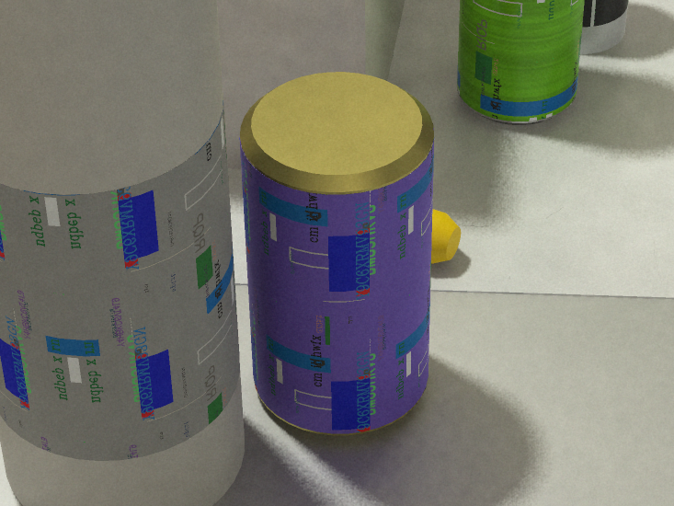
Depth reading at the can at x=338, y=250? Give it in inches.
About 26.2 inches
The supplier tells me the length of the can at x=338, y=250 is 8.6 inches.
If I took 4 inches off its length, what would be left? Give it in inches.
4.6 inches
